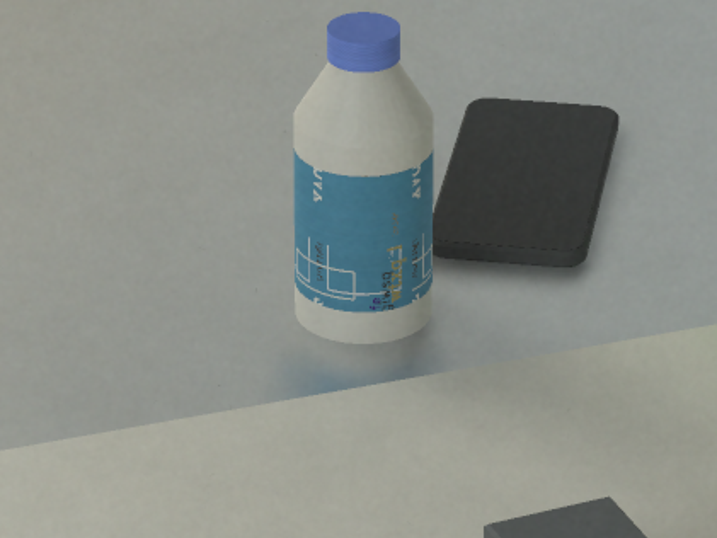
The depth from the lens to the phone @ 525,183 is 187 centimetres.
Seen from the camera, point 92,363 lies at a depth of 174 centimetres.
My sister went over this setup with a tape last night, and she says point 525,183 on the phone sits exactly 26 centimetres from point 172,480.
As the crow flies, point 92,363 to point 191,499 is 11 centimetres.
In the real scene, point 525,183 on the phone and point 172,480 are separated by 26 centimetres, point to point.
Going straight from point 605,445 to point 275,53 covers 36 centimetres.
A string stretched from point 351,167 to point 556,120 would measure 21 centimetres.
